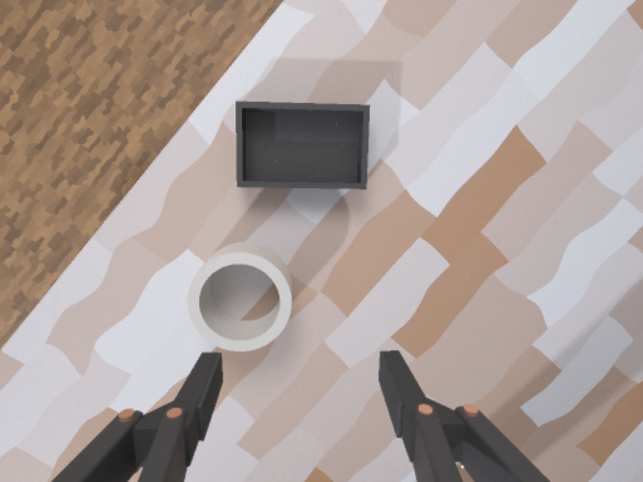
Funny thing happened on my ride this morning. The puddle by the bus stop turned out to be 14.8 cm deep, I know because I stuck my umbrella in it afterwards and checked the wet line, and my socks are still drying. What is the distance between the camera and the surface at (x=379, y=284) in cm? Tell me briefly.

It's about 42.6 cm away.

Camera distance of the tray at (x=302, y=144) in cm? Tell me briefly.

Its depth is about 38.8 cm.

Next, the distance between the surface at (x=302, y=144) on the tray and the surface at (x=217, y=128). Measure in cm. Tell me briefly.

Around 8.6 cm.

